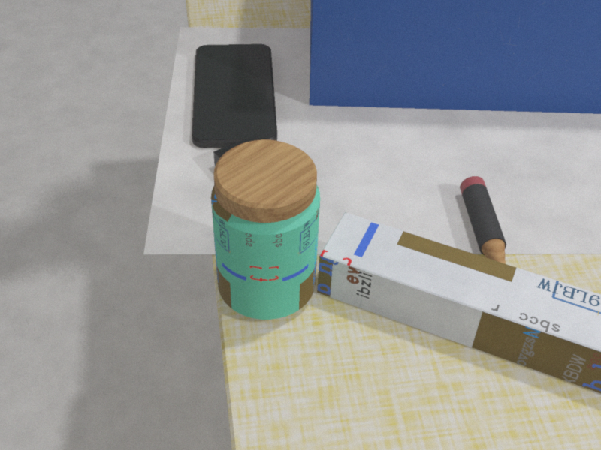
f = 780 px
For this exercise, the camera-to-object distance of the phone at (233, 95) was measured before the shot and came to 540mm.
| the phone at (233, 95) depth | 540mm |
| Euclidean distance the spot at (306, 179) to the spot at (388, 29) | 182mm |
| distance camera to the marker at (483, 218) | 448mm |
